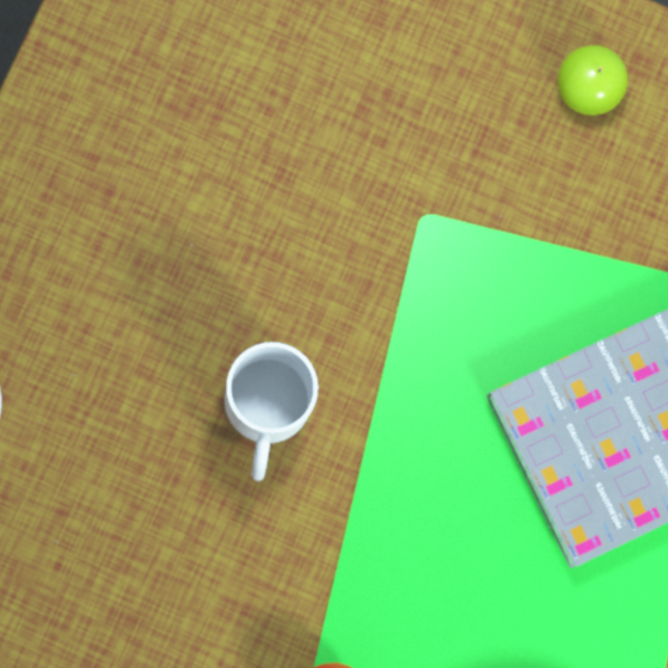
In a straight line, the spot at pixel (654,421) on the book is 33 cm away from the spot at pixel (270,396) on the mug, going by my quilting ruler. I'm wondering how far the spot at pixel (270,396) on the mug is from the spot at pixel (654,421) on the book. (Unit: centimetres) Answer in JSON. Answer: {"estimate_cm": 33}
